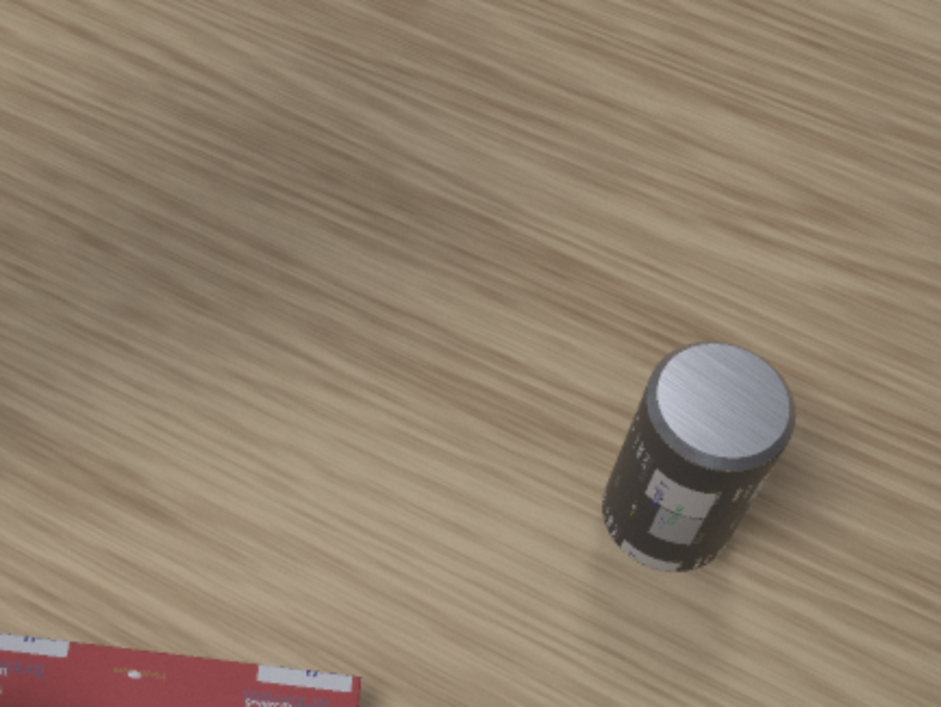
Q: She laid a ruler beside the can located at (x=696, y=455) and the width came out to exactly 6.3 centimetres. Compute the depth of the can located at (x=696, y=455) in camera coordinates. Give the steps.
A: Physical span = 6.3 cm (given)
Edge pixels: (631, 424), (759, 488)
Apparent span = sqrt((759 - 631)^2 + (488 - 424)^2) = 143 px
Focal length: about 1530 px
Depth = focal length * physical span / apparent span = 1530 * 6.3 / 143 = 67.4 cm
